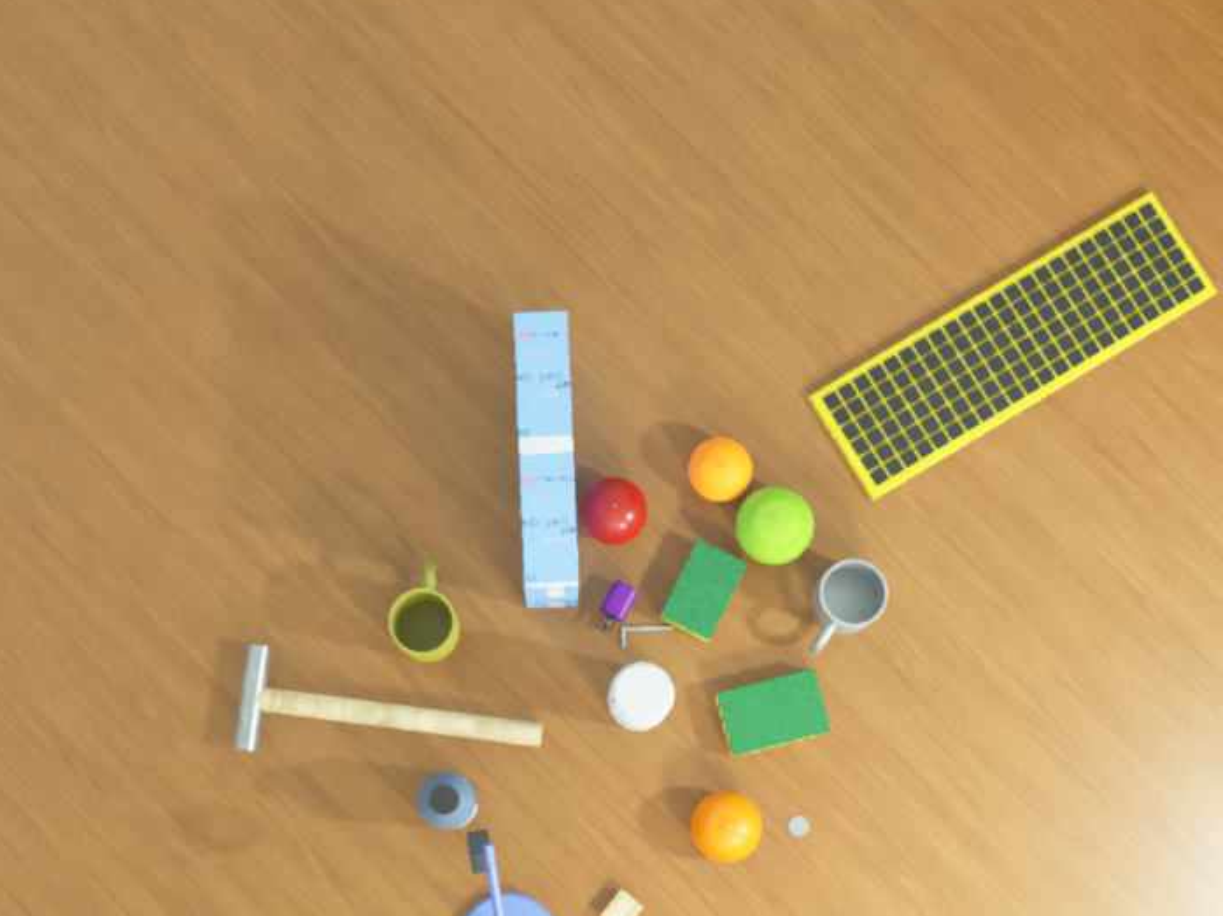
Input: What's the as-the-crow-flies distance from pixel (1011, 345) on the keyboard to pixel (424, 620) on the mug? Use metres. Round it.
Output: 0.7
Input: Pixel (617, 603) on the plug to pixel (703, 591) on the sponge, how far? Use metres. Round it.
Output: 0.1
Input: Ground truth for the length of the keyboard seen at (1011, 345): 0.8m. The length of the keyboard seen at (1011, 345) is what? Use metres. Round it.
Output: 0.8
